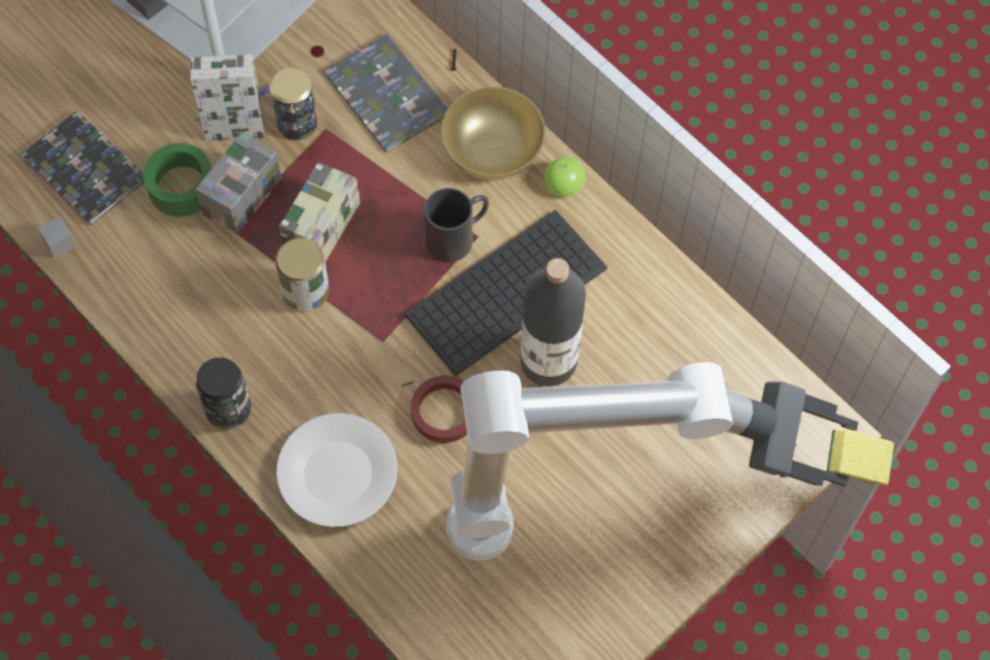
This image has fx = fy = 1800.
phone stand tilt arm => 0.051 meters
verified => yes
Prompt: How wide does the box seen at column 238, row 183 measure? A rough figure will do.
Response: Roughly 0.1 meters

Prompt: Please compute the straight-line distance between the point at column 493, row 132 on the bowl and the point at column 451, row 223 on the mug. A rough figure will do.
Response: Roughly 0.2 meters

